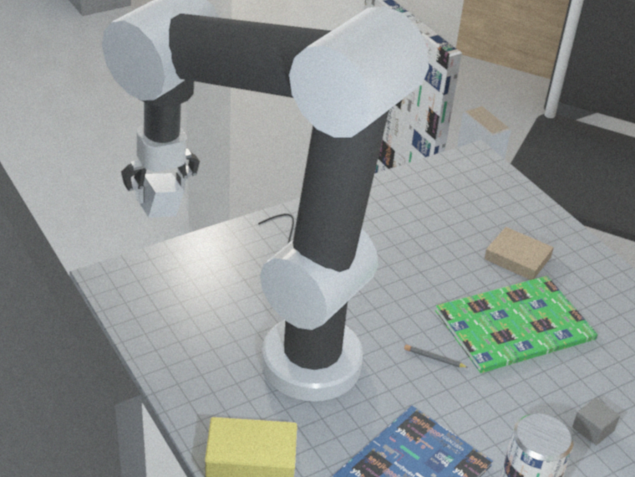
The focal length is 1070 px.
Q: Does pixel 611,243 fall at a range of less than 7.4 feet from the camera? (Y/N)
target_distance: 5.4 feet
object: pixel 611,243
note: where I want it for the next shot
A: N.
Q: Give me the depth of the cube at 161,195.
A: 5 feet.
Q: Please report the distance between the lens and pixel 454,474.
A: 4.6 feet.
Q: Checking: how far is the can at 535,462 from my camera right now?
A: 4.3 feet.
